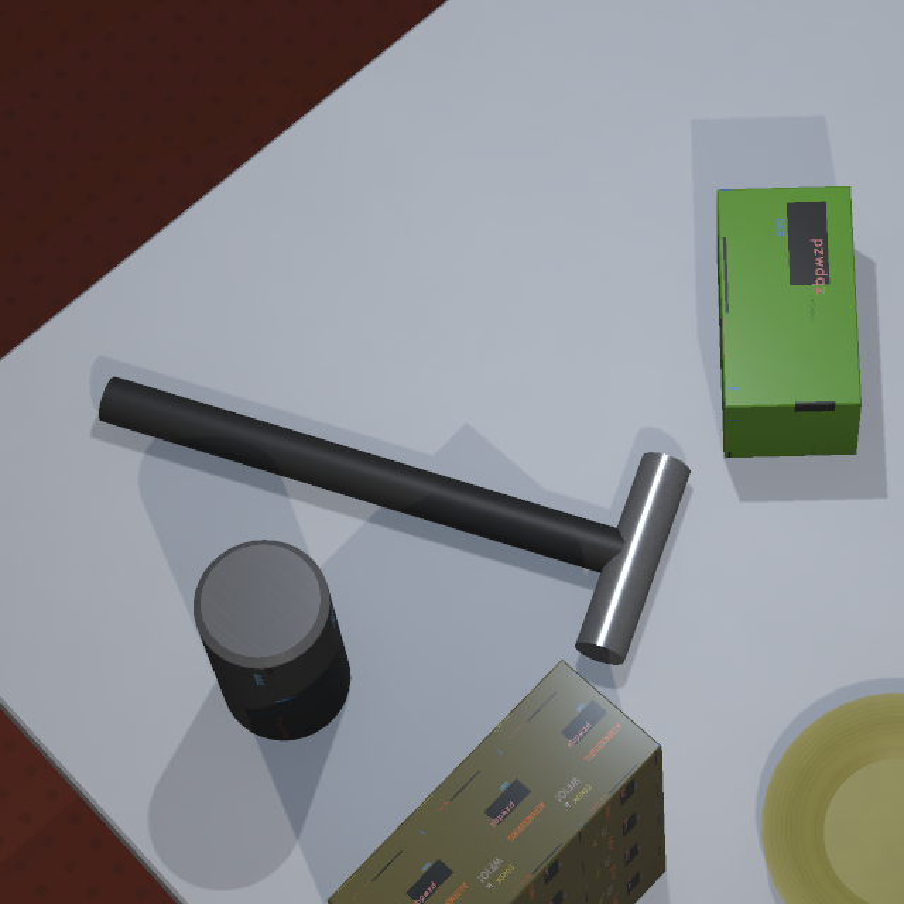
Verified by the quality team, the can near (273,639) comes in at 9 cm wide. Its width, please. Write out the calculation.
Physical size = 9.0 cm, as given
Answer: 9.0 cm
